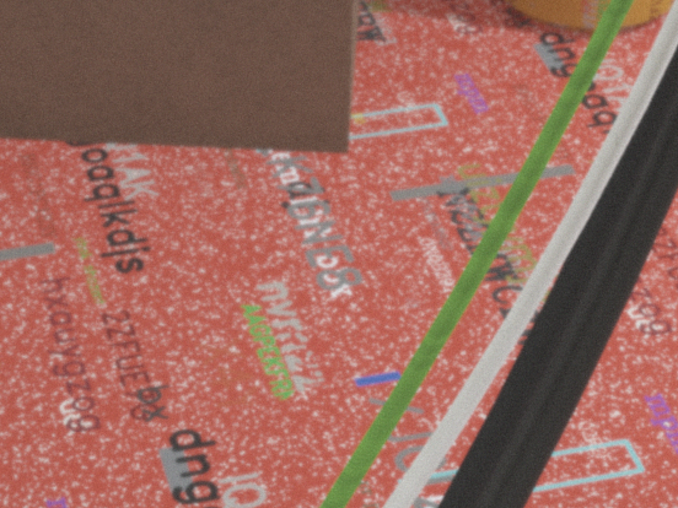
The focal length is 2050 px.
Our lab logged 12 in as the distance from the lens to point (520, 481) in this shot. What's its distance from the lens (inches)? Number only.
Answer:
12
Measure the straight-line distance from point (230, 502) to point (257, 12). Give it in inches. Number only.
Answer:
6
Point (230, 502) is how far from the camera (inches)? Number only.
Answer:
20
